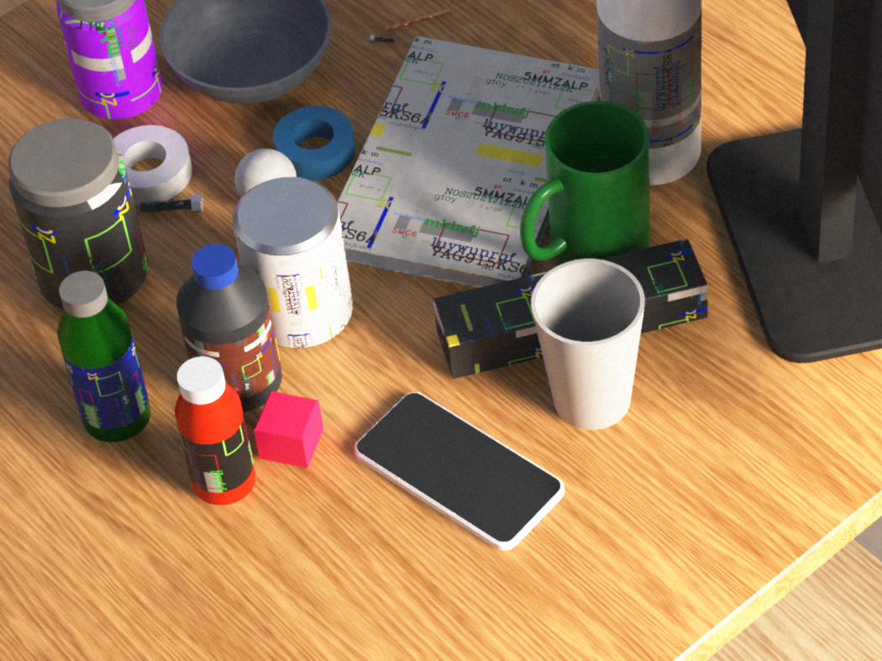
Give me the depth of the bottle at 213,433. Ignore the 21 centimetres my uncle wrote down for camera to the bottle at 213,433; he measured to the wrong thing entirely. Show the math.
Actual size ≈ 4.3 cm
Opposite edges: (181, 438), (245, 423)
Size in the image = √((245 - 181)² + (438 - 423)²) = 66 px
Focal length ≈ 2580 px
Distance = focal length × actual size / size in the image = 2580 × 4.3 / 66 = 168.1 cm
